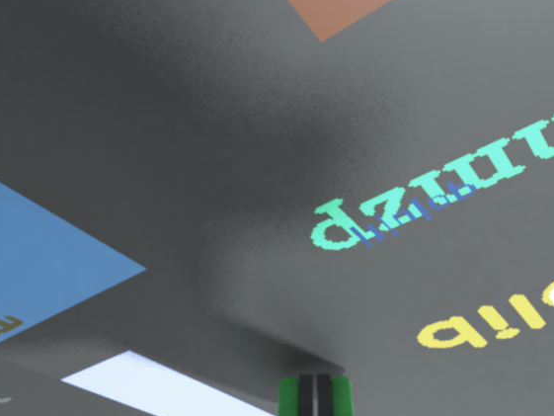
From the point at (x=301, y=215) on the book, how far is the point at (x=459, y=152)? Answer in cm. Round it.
approximately 2 centimeters

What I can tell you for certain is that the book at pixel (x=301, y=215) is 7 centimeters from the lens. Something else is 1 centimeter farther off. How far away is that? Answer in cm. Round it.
8 centimeters

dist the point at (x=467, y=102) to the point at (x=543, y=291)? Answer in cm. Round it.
approximately 4 centimeters

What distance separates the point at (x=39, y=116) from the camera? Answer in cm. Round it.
approximately 6 centimeters

